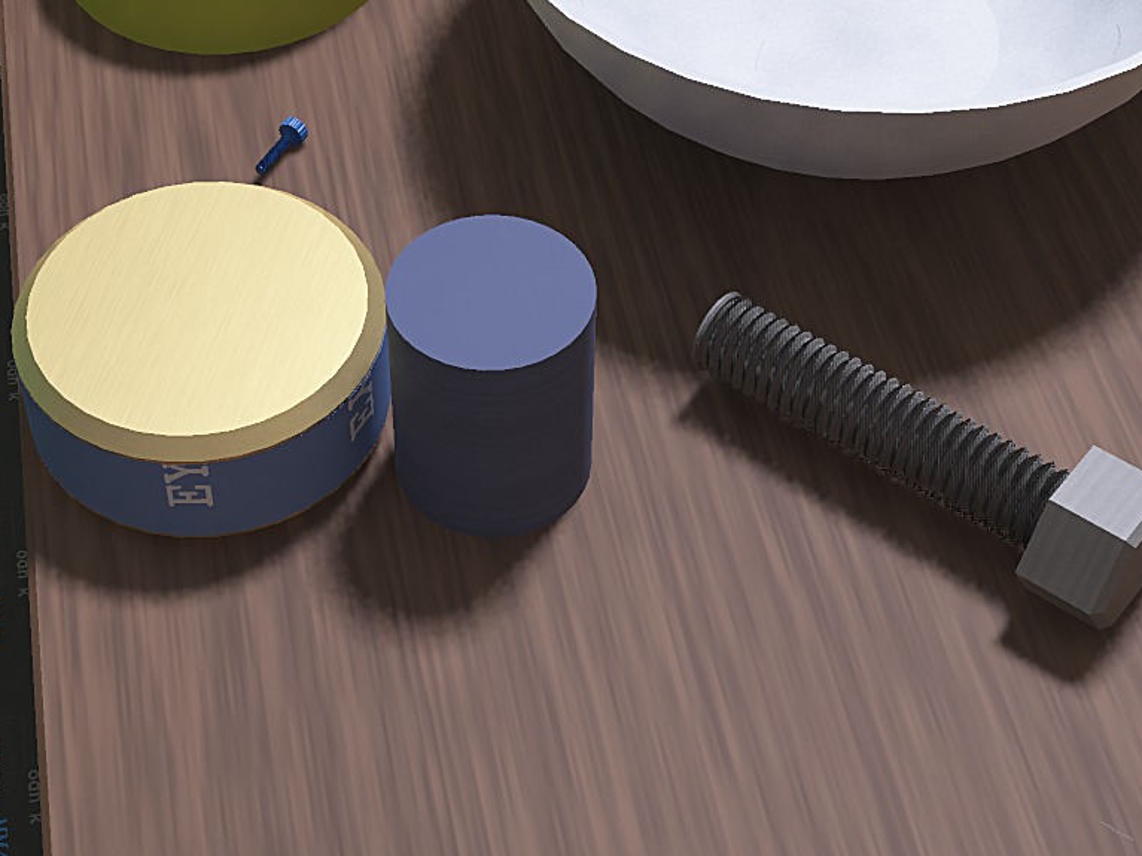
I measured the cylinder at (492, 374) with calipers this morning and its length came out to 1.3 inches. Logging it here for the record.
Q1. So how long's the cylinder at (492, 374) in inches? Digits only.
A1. 1.3

